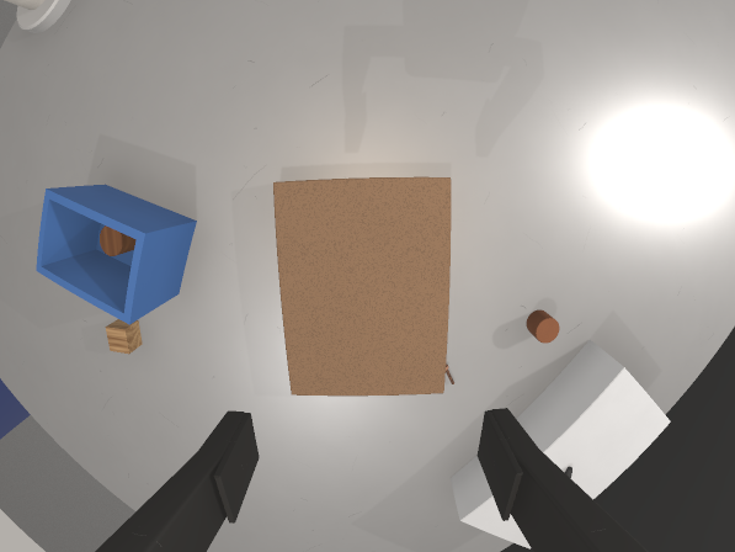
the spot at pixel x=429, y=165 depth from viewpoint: 27.2 cm
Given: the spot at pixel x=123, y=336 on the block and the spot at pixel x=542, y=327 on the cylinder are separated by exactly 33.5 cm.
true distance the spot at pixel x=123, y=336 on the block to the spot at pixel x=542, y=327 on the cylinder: 33.5 cm
